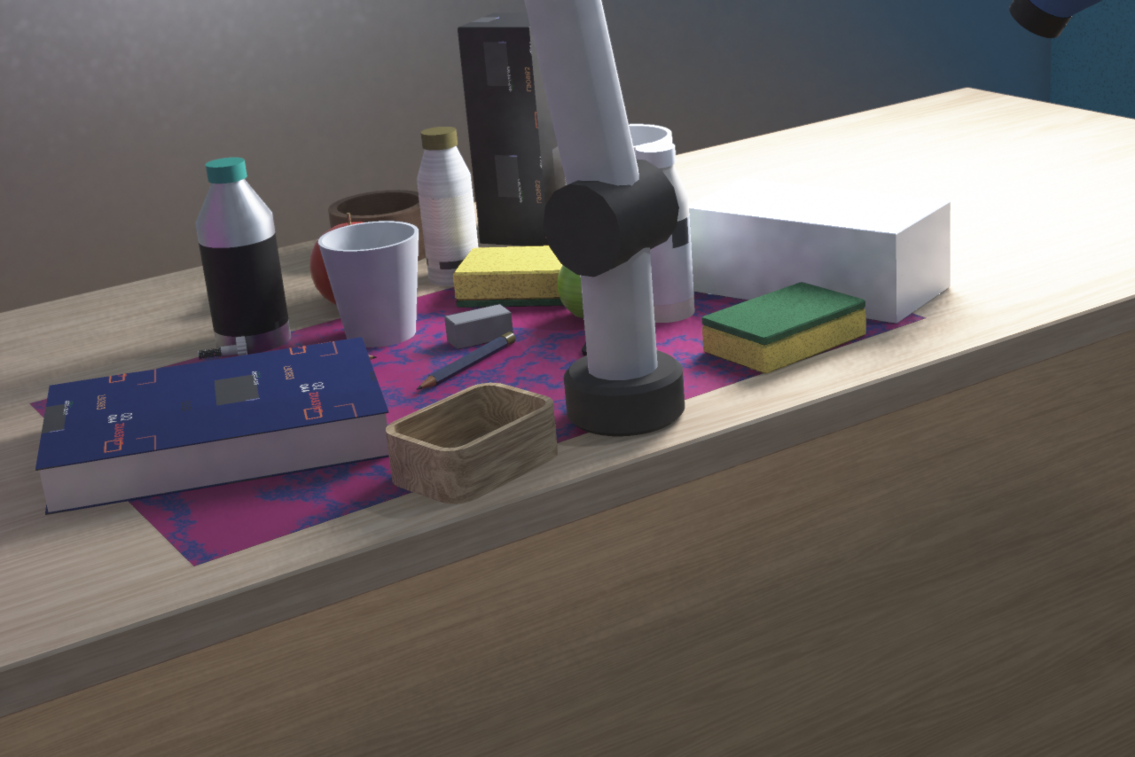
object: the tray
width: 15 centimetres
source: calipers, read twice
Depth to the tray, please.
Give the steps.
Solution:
Real size ≈ 15.0 cm, as given
Edge pixels: (392, 479), (552, 406)
Size in pixels = sqrt((552 - 392)^2 + (479 - 406)^2) = 176 px
Focal length ≈ 1640 px
Depth = focal length * real size / size in pixels = 1640 * 15.0 / 176 = 139.8 cm
